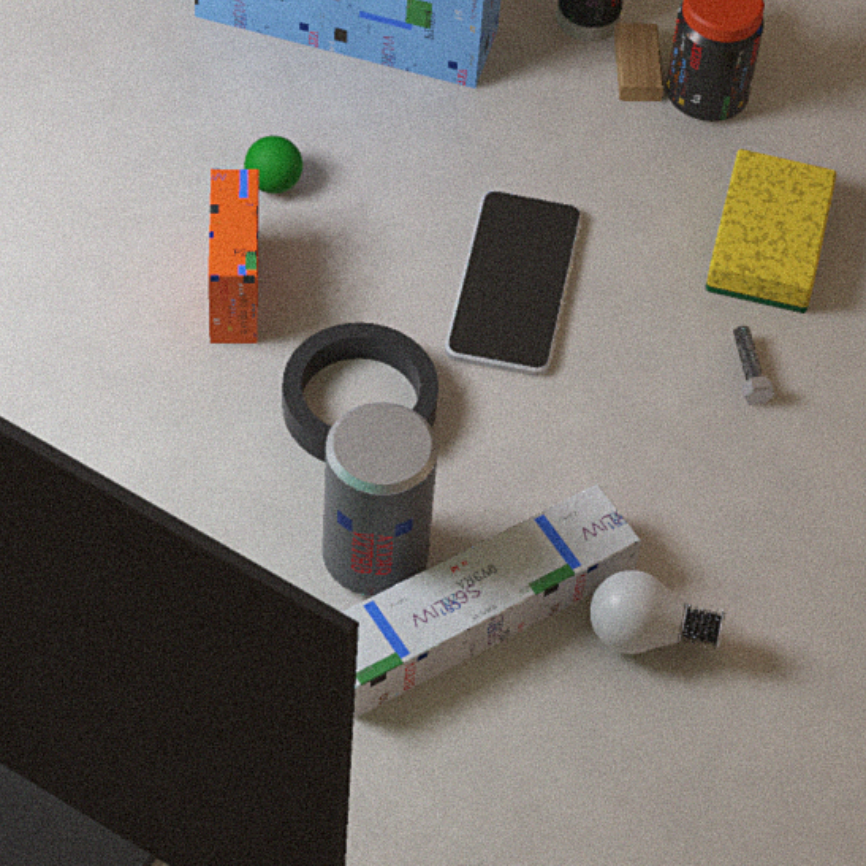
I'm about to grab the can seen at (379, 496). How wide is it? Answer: Approximately 6 cm
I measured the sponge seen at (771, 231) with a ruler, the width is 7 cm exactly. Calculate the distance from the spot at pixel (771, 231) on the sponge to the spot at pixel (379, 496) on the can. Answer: Approximately 39 cm
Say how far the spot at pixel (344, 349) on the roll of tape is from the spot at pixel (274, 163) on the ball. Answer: Approximately 14 cm
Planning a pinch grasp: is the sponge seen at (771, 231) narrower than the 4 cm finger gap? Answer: No
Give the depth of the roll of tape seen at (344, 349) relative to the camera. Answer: Approximately 180 cm
